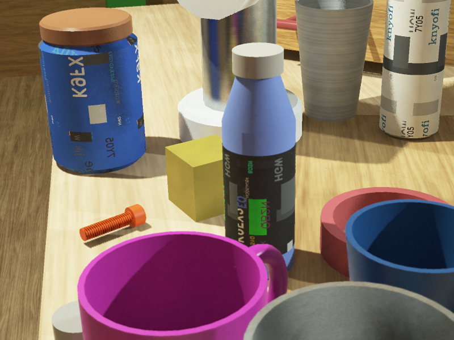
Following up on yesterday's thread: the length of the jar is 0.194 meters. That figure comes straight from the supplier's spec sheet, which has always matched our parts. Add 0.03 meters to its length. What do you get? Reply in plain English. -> It works out to 0.224 meters.
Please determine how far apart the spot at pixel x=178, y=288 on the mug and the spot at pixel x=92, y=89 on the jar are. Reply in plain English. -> The direct distance between the spot at pixel x=178, y=288 on the mug and the spot at pixel x=92, y=89 on the jar works out to 0.364 meters.
